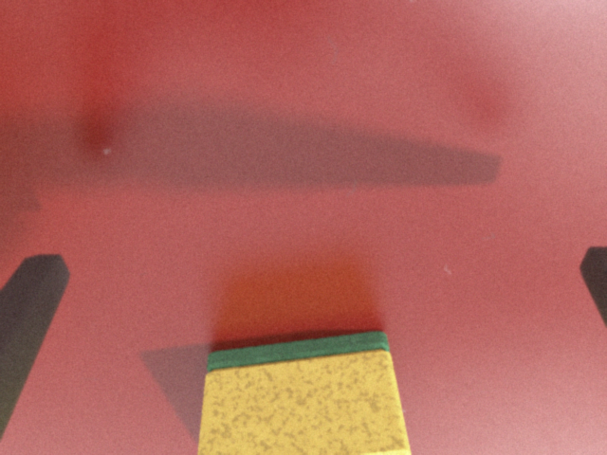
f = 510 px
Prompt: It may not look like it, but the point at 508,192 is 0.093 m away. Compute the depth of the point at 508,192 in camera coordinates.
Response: 0.093 m

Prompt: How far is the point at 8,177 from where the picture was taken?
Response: 0.085 m

